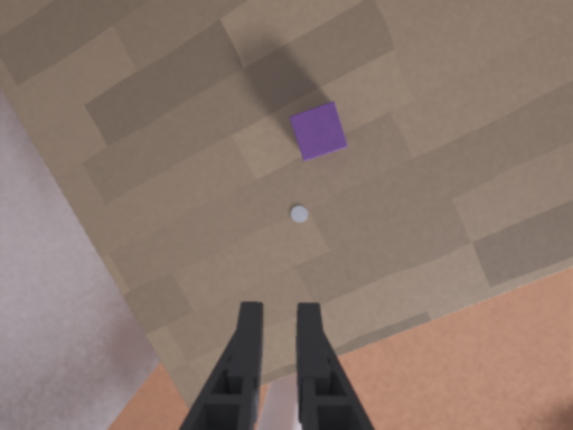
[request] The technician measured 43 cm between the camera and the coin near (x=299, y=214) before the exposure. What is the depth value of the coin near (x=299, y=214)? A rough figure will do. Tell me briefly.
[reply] Depth: 43 cm.
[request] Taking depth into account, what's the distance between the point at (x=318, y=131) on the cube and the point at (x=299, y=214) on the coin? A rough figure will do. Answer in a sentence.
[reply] It comes to 10 cm.
